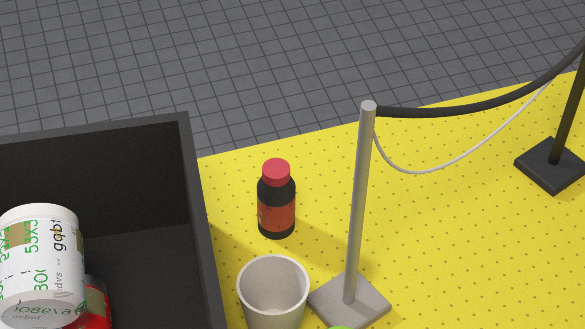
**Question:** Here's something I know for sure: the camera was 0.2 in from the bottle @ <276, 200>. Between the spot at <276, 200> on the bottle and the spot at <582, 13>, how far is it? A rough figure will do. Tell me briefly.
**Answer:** 73 in

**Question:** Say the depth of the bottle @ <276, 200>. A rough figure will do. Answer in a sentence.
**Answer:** Roughly 39 in. The 0.2 in figure must have the wrong number or unit.

